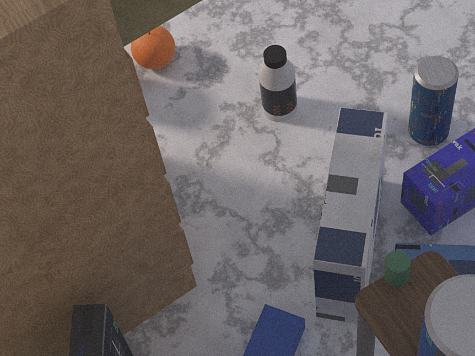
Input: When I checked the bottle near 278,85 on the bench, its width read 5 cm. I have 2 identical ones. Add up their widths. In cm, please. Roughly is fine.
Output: 10 cm
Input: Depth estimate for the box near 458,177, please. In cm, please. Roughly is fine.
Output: 115 cm
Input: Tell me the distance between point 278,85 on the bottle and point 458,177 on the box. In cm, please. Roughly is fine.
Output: 27 cm
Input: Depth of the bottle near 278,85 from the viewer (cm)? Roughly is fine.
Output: 127 cm
